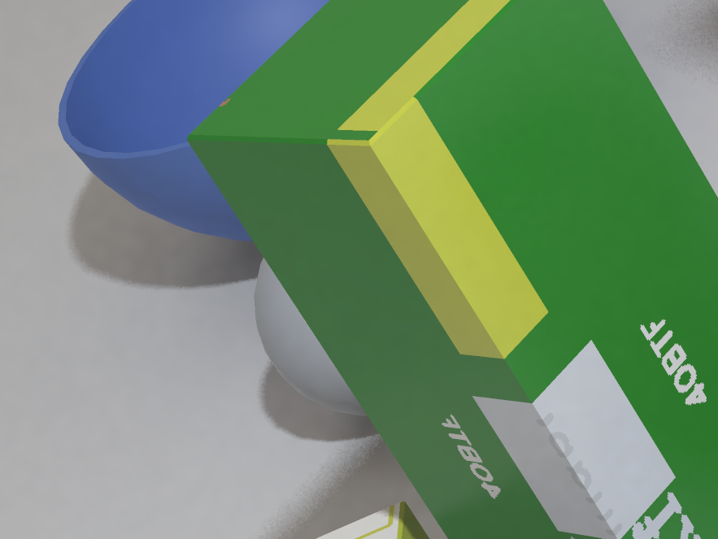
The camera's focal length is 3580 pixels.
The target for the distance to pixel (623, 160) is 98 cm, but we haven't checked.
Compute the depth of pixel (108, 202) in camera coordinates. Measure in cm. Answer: Approx. 130.8 cm
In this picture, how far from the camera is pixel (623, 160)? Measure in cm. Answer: Approx. 77.1 cm
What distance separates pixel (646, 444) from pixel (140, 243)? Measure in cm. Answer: Approx. 50.5 cm
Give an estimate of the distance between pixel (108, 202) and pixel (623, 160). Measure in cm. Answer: Approx. 55.7 cm
